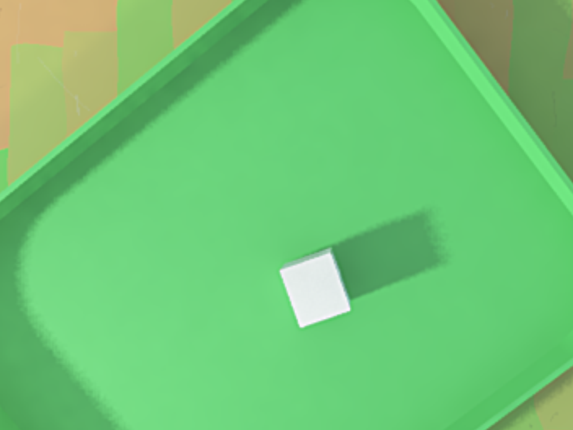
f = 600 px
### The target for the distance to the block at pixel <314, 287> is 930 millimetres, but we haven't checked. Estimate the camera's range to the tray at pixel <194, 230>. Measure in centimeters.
25.6

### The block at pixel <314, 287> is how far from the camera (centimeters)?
23.3

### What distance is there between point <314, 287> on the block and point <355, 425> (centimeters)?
6.8

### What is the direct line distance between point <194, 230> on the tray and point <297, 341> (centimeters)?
6.3

